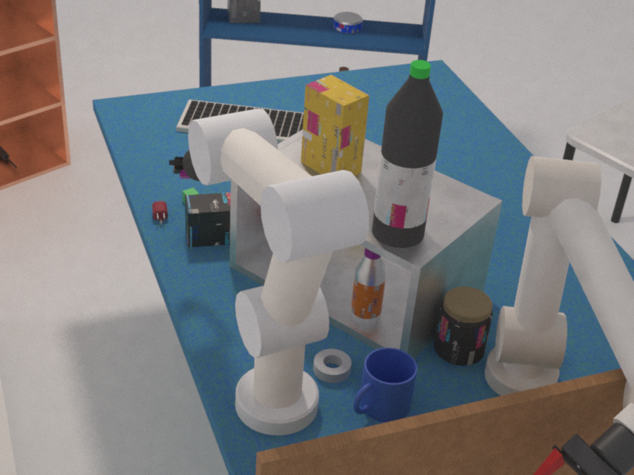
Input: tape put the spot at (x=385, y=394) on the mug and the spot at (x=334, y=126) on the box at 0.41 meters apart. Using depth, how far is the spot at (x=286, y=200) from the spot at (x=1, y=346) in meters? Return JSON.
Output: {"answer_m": 1.4}
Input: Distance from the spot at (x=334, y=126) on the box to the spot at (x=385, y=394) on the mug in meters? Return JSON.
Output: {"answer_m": 0.41}
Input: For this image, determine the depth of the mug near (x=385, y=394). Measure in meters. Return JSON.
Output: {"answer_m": 1.43}
